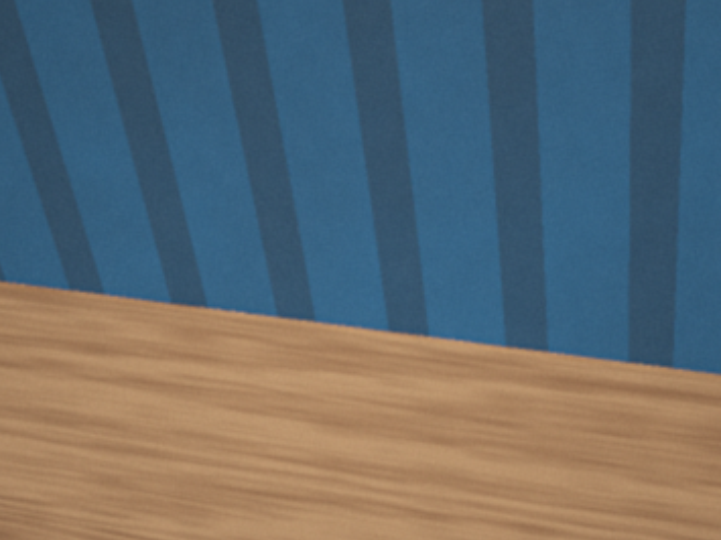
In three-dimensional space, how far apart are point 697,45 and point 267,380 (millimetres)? About 175 millimeters
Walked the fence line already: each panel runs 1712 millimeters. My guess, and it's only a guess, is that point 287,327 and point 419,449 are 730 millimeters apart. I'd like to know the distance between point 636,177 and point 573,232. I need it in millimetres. About 24 millimeters
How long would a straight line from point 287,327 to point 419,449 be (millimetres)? About 69 millimeters
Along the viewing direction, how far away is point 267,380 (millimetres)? About 217 millimeters
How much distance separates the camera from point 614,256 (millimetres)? About 188 millimeters
